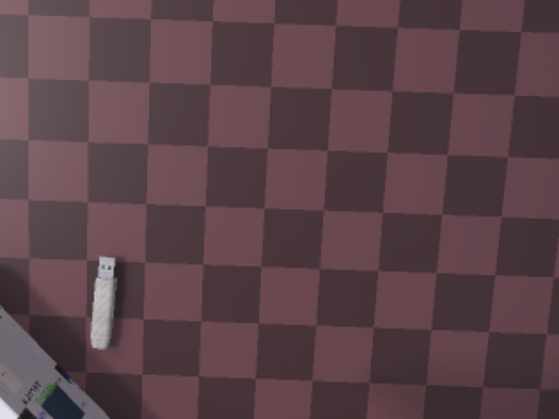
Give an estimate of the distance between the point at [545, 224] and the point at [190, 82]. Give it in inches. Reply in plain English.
The distance from the point at [545, 224] to the point at [190, 82] is 8.1in.
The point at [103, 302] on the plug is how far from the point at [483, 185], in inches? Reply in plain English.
From the point at [103, 302] on the plug to the point at [483, 185] it is 8.4in.
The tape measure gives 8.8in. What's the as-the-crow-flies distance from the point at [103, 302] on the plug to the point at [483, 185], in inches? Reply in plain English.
A straight line from the point at [103, 302] on the plug to the point at [483, 185] would be 8.8in long.
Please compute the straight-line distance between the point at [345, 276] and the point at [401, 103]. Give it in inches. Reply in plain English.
Taking depth into account, the point at [345, 276] and the point at [401, 103] are 4in apart.
